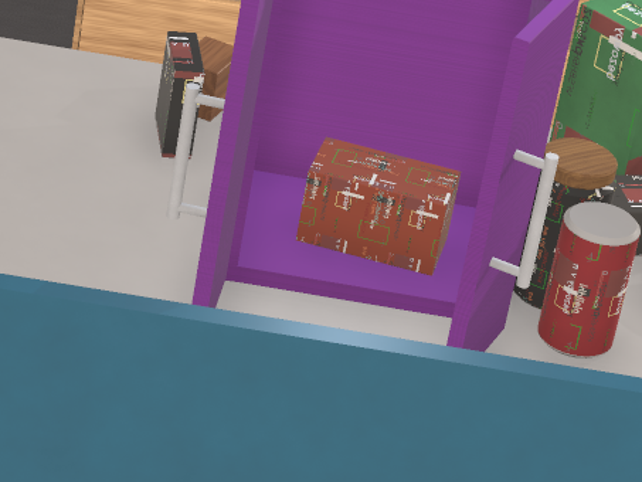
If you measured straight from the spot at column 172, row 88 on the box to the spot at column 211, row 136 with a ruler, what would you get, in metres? 0.1m
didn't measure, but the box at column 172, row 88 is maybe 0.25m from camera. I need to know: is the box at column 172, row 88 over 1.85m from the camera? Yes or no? yes
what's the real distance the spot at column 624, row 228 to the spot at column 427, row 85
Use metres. 0.25m
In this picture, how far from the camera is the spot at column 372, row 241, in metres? 2.57m
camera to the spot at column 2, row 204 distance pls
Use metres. 2.59m
